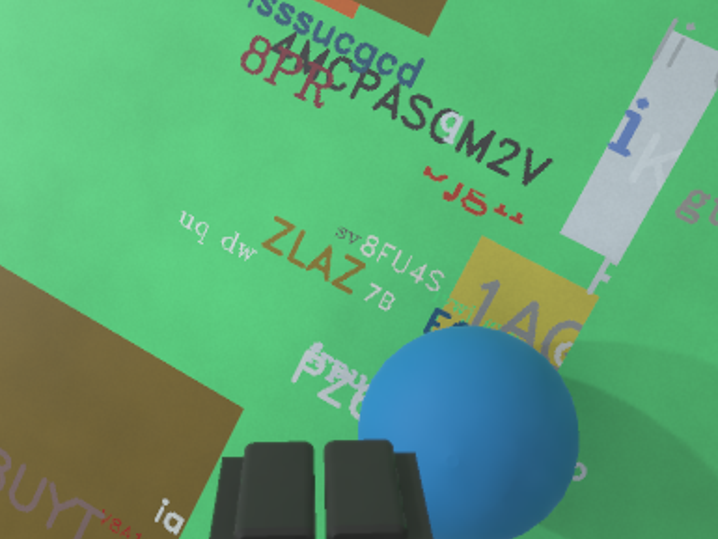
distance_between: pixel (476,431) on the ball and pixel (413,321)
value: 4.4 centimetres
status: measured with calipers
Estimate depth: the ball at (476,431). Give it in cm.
14.9 centimeters
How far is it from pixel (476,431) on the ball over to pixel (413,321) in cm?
4.4 centimeters
